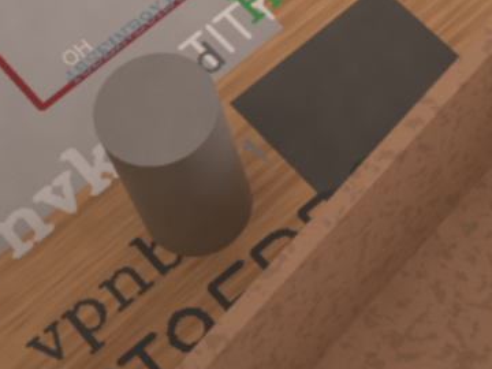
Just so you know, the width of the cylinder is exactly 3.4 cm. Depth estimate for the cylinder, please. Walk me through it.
True size ≈ 3.4 cm, as given
Edge pixels: (122, 182), (228, 128)
Size in pixels = √((228 − 122)² + (182 − 128)²) = 119 px
Focal length ≈ 1470 px
Distance = focal length × true size ÷ size in pixels = 1470 × 3.4 ÷ 119 = 42.0 cm
